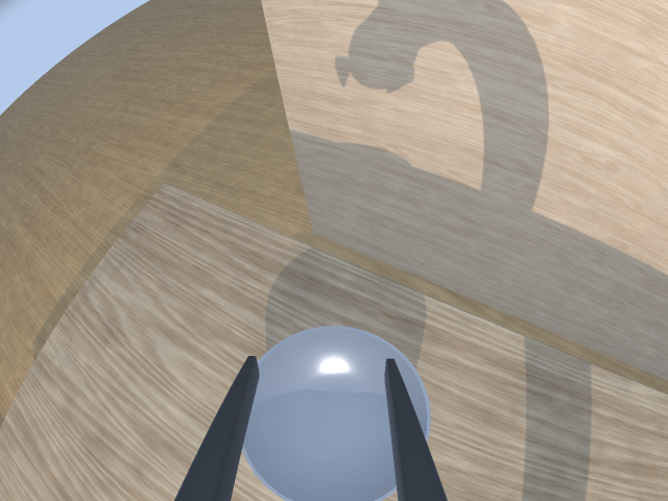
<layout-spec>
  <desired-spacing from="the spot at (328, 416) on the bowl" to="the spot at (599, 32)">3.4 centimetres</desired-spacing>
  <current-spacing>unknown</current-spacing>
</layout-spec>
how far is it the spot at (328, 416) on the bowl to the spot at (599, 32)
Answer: They're about 57.3 centimetres apart.
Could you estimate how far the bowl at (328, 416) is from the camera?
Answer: Estimated at 32.5 centimetres.
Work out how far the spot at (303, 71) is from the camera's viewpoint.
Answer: The camera is 64.5 centimetres from the spot at (303, 71).
